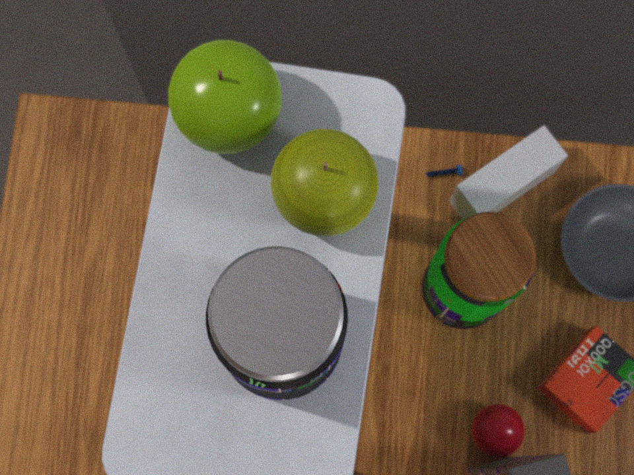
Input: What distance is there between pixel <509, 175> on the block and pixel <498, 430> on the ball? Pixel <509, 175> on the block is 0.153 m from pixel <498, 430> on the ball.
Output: I'll go with the given 0.153 m.
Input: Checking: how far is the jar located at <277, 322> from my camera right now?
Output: 0.379 m from the camera.
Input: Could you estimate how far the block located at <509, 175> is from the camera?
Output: The depth is 0.644 m.
